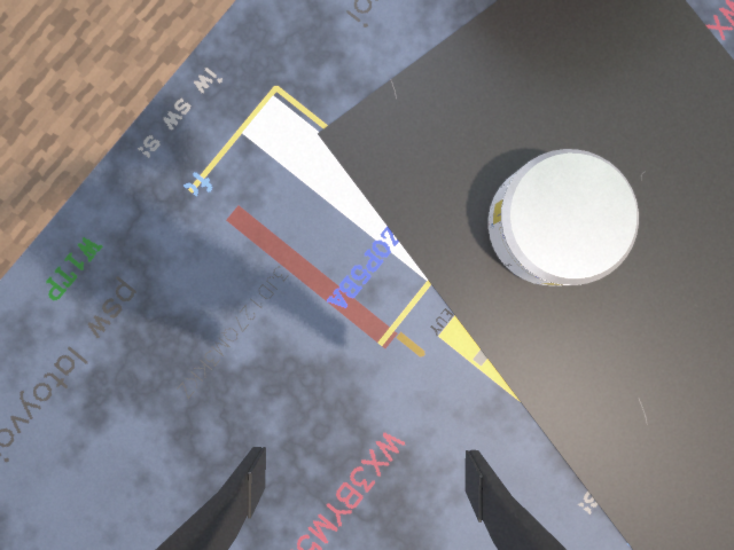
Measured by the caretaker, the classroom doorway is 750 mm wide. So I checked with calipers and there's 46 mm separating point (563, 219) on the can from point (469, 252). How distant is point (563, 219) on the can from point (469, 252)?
46 mm
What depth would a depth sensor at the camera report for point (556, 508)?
197 mm
